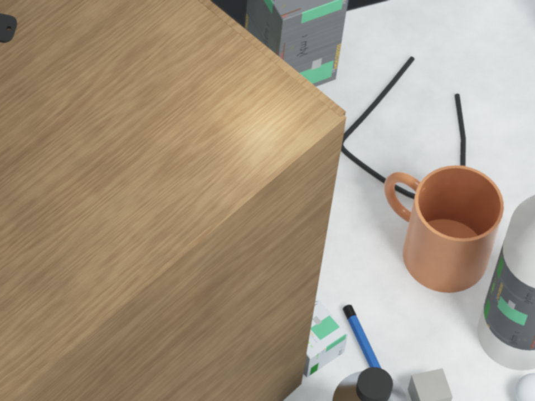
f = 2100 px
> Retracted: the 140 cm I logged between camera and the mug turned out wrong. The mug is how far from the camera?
198 cm.
